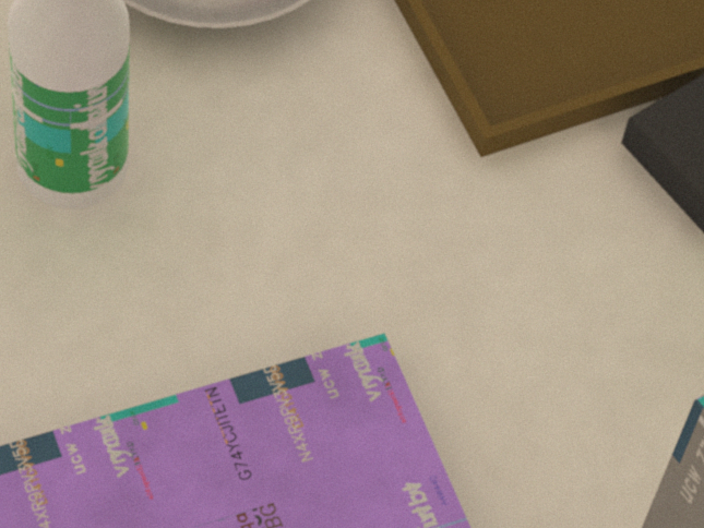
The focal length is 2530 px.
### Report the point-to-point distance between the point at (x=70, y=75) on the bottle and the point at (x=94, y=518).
Measured in 3D, the distance from the point at (x=70, y=75) on the bottle to the point at (x=94, y=518) is 0.22 meters.

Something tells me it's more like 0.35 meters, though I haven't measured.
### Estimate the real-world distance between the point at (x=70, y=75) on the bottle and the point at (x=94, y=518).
The direct distance between the point at (x=70, y=75) on the bottle and the point at (x=94, y=518) works out to 0.22 meters.

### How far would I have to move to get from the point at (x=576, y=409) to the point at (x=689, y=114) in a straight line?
The 3D distance between the point at (x=576, y=409) and the point at (x=689, y=114) comes to 0.18 meters.

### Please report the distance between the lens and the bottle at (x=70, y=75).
The depth of the bottle at (x=70, y=75) is 1.23 meters.

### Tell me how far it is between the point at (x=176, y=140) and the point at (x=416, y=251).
The distance from the point at (x=176, y=140) to the point at (x=416, y=251) is 0.14 meters.

